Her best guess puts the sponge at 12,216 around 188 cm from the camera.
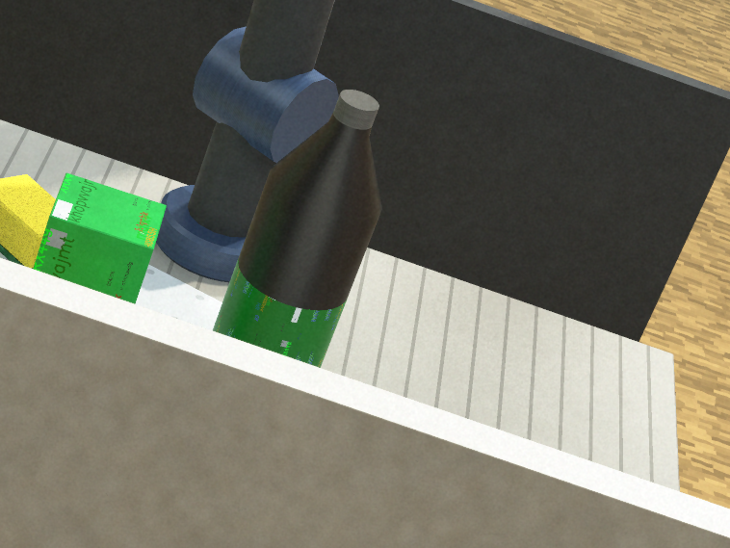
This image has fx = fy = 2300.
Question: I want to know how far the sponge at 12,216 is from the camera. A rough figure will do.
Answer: About 191 cm

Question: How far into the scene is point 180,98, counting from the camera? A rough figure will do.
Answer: About 233 cm

